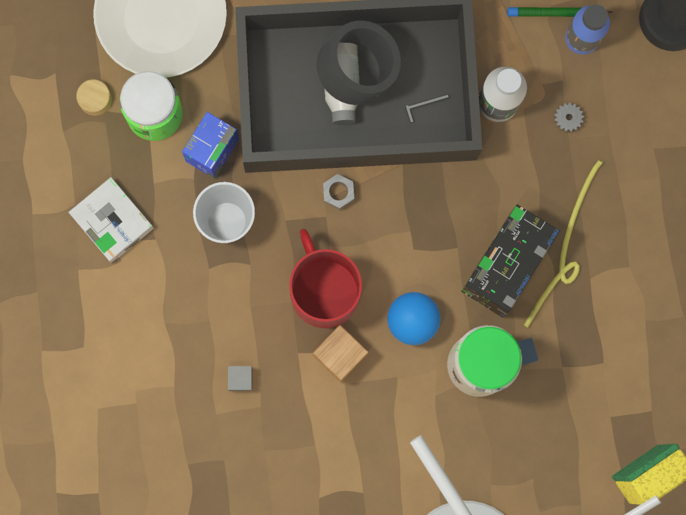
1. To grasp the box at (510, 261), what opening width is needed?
I'd estimate 0.06 m.
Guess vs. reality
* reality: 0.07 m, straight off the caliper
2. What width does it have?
It's 0.07 m, as stated.
